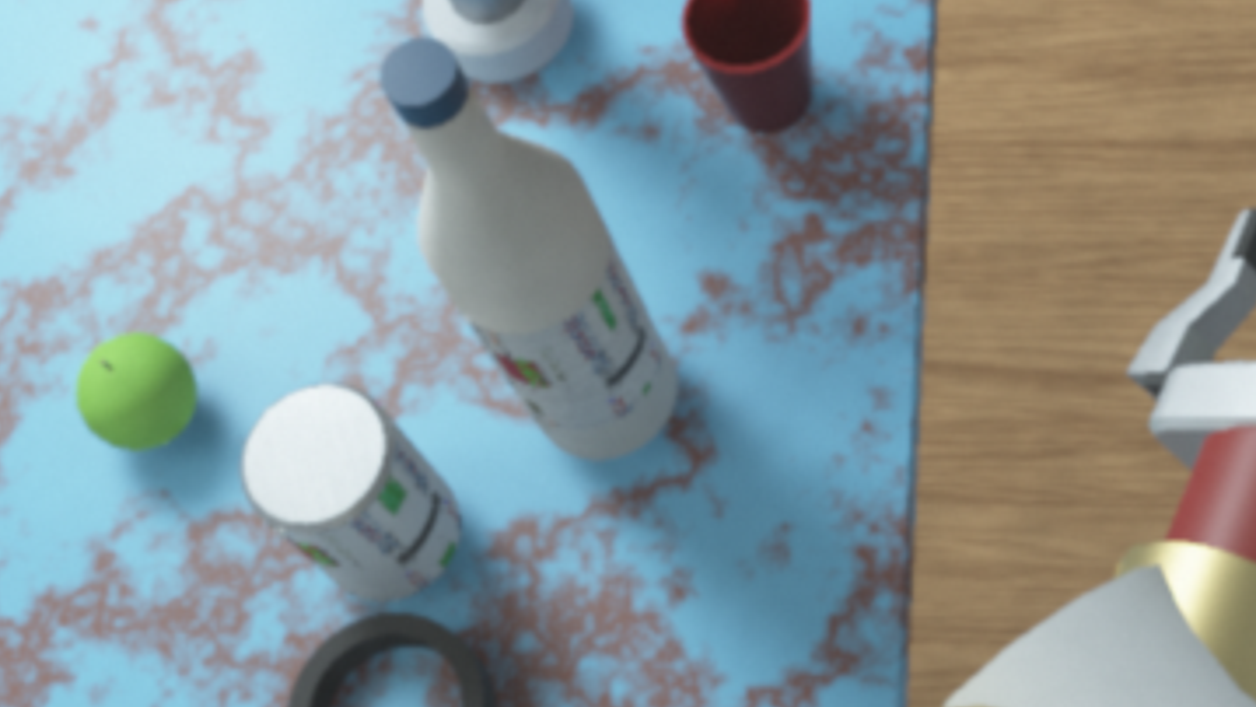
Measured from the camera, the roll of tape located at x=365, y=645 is 942 mm away.
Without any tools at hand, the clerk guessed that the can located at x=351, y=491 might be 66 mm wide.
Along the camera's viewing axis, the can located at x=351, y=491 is 872 mm out.
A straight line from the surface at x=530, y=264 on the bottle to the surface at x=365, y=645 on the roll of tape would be 244 mm long.
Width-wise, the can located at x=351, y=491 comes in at 69 mm.
